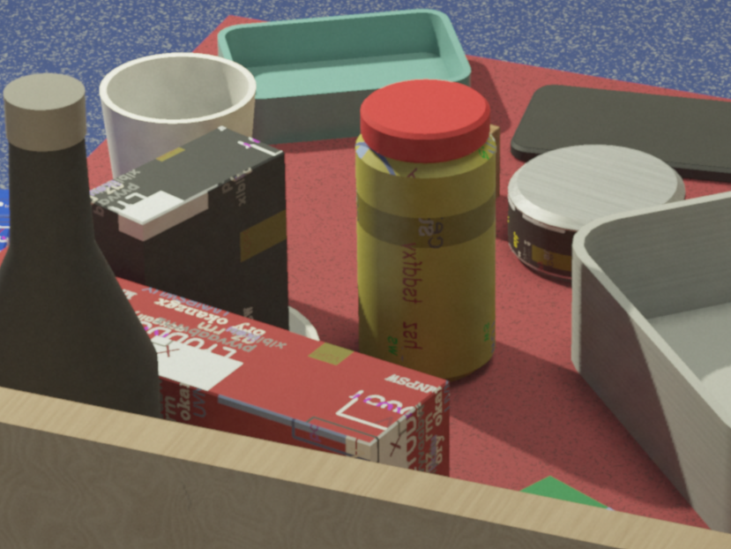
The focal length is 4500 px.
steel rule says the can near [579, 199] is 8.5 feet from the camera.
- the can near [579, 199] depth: 8.5 feet.
